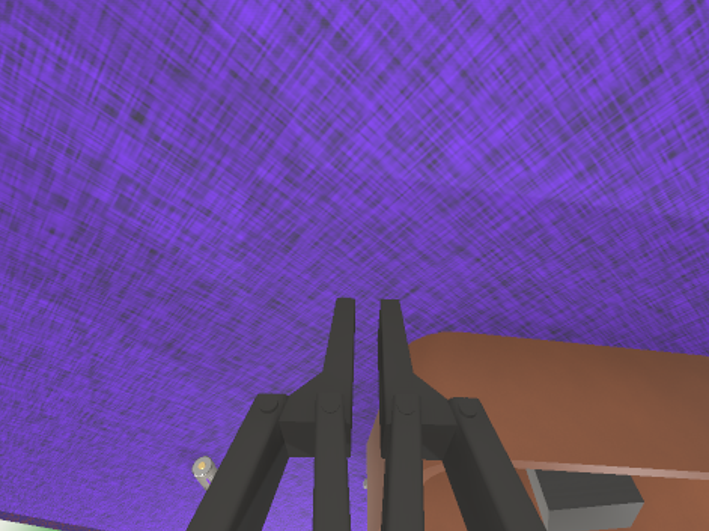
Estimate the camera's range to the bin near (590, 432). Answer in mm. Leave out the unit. 143
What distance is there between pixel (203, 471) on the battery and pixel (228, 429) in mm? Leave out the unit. 49
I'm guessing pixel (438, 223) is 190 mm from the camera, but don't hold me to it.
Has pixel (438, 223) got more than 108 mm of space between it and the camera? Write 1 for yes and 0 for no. 1
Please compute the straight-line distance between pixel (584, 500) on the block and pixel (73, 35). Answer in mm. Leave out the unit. 274
